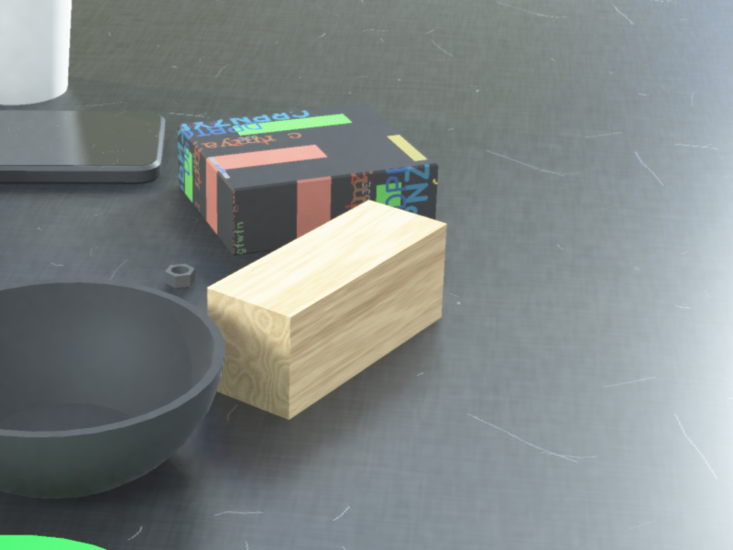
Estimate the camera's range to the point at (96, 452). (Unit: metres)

0.452 m.

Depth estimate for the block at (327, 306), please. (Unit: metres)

0.529 m.

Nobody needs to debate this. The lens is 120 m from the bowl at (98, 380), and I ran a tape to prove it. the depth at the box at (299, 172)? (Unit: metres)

0.641 m.

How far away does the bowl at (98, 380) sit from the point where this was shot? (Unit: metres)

About 0.529 m, going by the photo. Is 120 m a typo?

